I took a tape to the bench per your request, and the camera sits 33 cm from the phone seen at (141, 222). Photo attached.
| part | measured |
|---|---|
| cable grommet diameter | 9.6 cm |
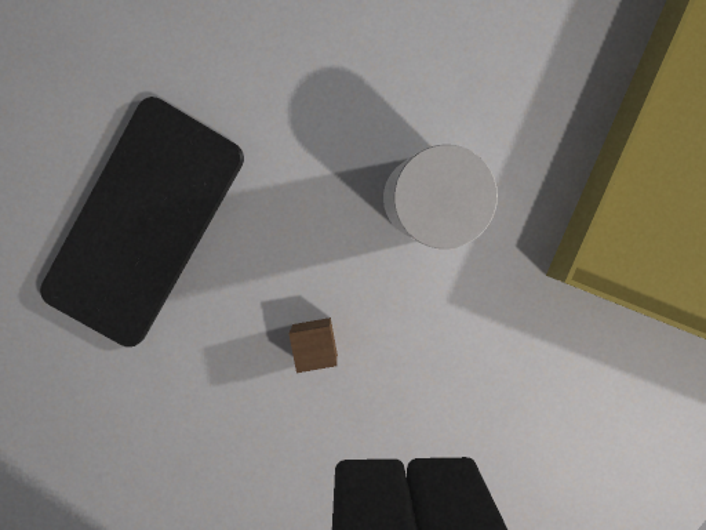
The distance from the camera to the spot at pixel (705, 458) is 36.1 cm.
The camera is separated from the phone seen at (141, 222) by 33 cm.
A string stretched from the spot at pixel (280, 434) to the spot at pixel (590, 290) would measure 20.9 cm.
